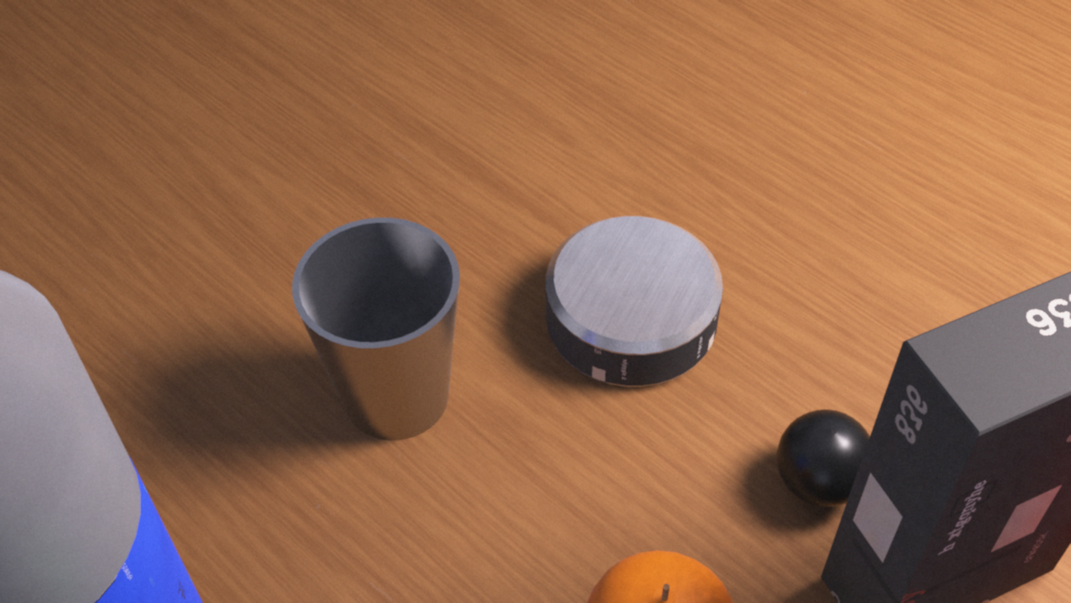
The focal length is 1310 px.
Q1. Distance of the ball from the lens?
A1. roughly 55.8 cm

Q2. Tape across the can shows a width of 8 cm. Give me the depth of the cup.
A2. roughly 59.3 cm

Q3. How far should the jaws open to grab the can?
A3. 8 cm

